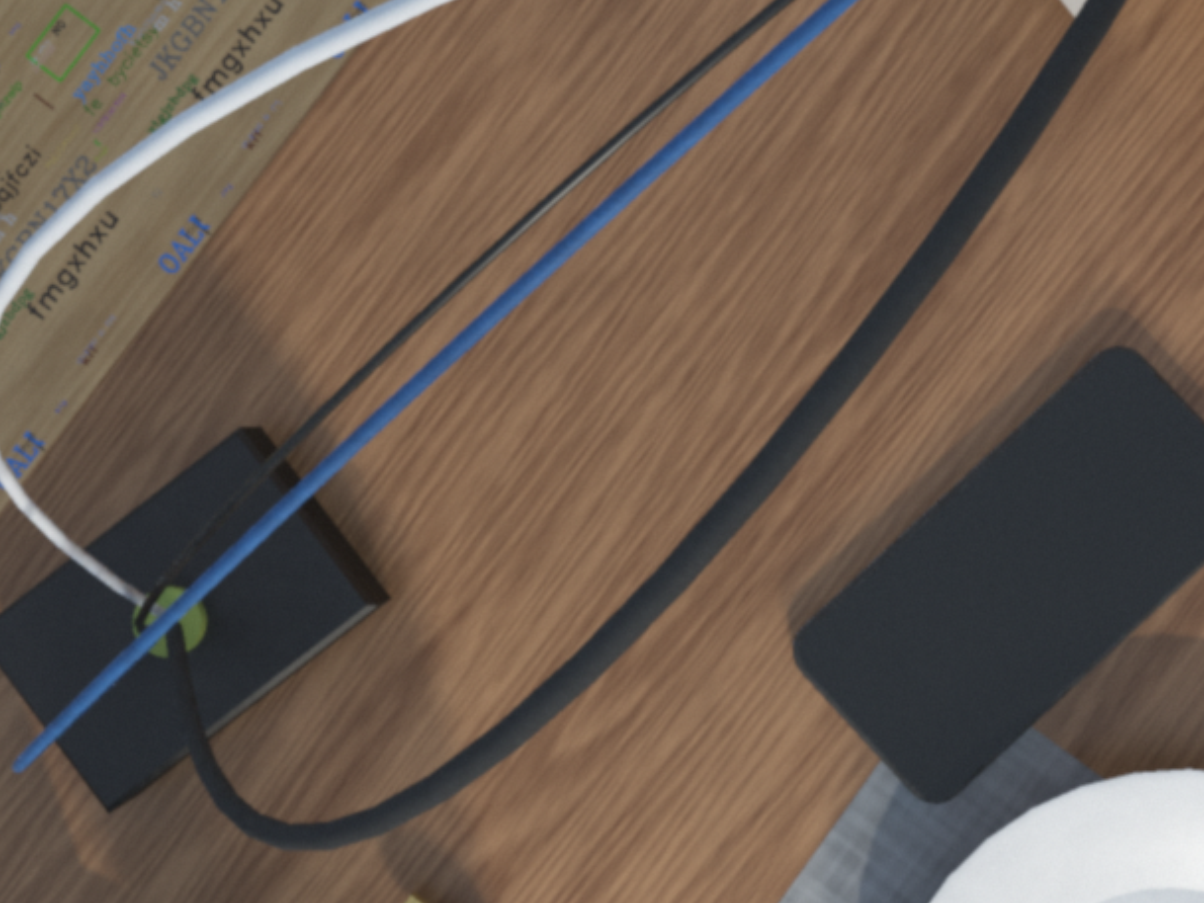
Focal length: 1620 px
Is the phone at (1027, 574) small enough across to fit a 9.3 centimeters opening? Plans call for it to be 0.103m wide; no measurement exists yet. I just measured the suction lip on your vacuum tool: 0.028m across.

Yep.

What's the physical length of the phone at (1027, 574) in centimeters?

About 15.8 centimeters.

